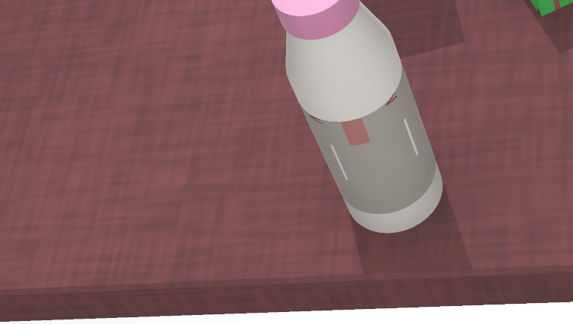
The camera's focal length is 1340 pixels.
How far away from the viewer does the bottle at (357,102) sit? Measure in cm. 49.8
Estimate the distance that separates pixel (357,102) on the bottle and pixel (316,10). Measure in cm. 4.6
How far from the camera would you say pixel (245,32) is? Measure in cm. 66.2
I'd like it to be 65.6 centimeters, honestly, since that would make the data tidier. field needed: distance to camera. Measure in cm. 66.2
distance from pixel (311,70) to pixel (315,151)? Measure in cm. 11.7
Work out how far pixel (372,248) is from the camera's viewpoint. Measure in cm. 56.5
